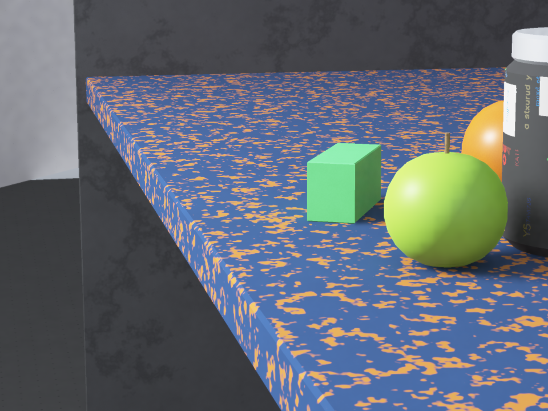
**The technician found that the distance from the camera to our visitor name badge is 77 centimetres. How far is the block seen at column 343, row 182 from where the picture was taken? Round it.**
The block seen at column 343, row 182 is at a depth of 79 centimetres.

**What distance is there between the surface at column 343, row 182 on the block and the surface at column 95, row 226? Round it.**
The direct distance between the surface at column 343, row 182 on the block and the surface at column 95, row 226 works out to 87 centimetres.

